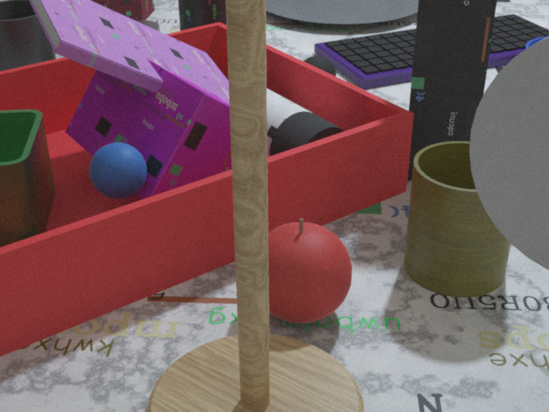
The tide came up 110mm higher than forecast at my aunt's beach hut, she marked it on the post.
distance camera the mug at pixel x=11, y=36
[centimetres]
85.9

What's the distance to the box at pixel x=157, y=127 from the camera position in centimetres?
61.3

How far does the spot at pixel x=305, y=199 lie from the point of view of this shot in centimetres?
61.9

